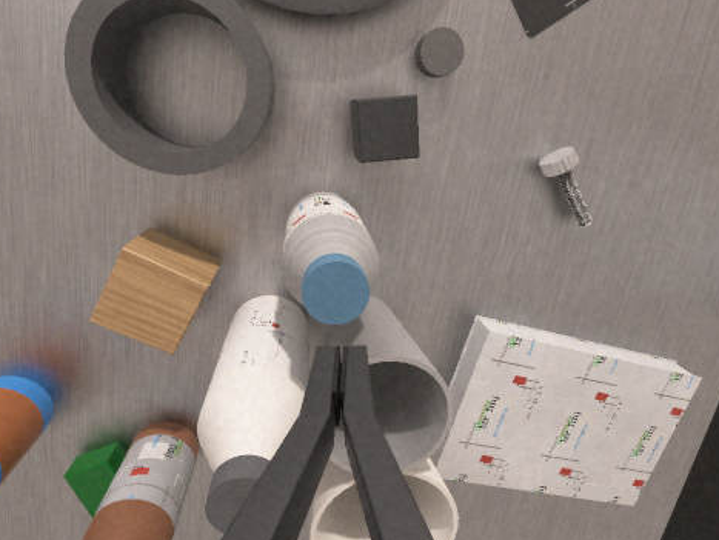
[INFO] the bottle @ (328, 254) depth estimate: 21.3 cm
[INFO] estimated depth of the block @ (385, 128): 27.3 cm
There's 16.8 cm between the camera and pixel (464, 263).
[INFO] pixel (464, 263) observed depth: 16.8 cm
